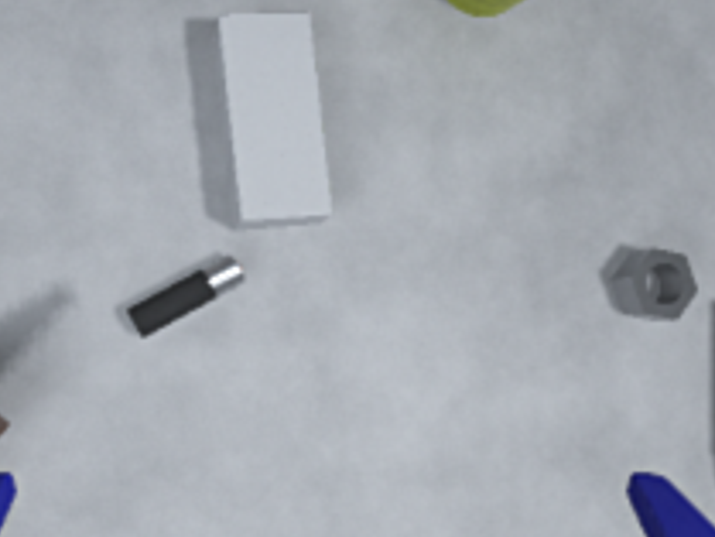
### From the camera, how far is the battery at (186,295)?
about 12.3 inches

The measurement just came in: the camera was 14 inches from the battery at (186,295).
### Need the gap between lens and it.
14 inches

